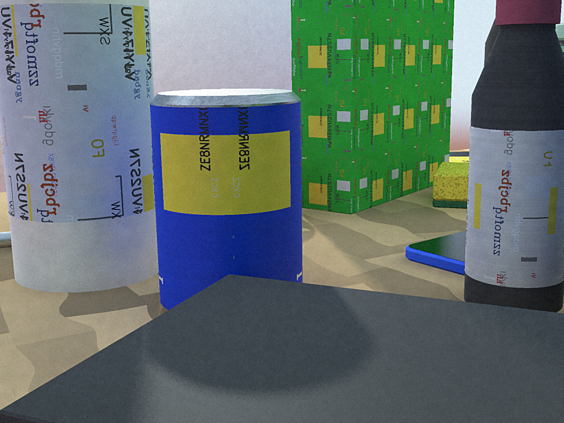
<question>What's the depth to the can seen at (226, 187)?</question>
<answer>roughly 332 mm</answer>
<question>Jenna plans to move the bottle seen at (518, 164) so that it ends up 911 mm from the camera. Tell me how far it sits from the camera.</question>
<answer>roughly 343 mm</answer>
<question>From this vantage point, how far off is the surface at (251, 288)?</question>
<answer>roughly 313 mm</answer>
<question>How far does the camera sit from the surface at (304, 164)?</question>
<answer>roughly 610 mm</answer>
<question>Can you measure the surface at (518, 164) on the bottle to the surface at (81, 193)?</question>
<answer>roughly 226 mm</answer>
